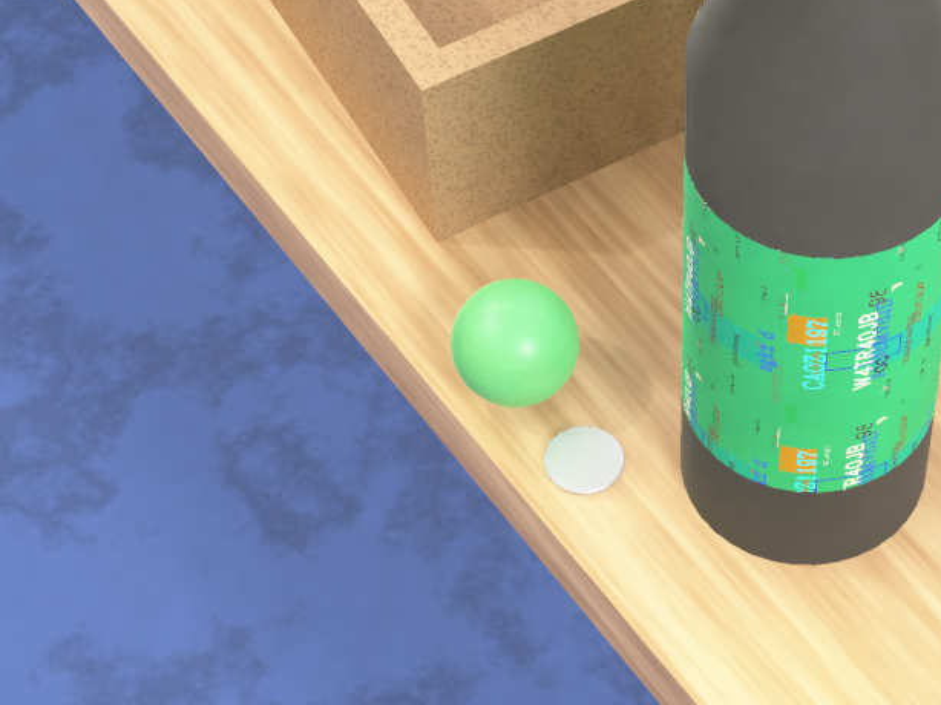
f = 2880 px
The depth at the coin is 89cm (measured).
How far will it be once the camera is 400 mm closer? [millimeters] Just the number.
490
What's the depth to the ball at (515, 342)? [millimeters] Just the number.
874
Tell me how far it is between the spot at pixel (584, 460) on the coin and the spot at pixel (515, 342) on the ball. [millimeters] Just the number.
45
